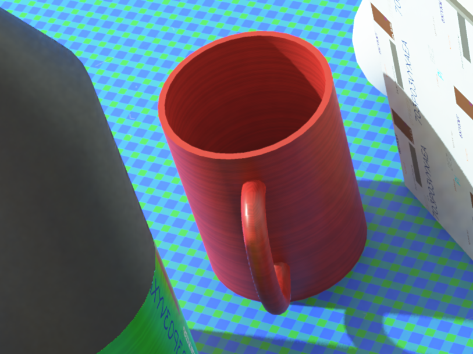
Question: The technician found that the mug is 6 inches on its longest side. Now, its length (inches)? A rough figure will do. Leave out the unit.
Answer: 6

